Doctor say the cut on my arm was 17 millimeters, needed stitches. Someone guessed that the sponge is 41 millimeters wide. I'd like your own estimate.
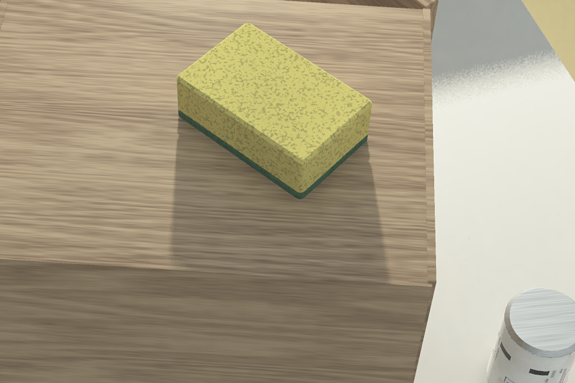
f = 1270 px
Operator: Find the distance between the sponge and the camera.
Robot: The sponge sits about 825 millimeters away.
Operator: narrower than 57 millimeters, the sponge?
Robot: no
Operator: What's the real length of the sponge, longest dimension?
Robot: That's around 119 millimeters.
